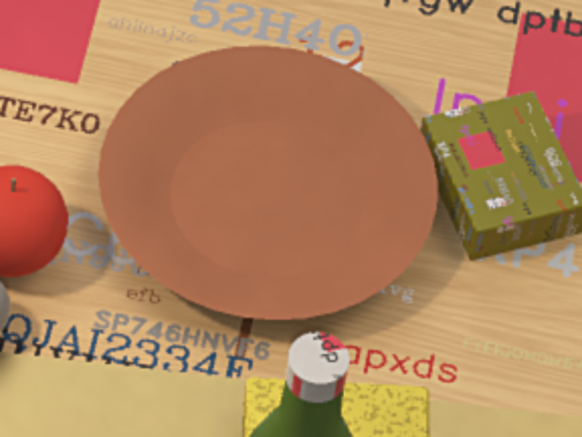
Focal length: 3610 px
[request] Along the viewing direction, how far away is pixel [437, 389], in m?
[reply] Roughly 2.04 metres
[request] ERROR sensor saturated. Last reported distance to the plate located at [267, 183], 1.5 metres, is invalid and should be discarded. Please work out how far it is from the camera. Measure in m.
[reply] Roughly 2.11 metres
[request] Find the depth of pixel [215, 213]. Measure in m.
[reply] Roughly 2.1 metres
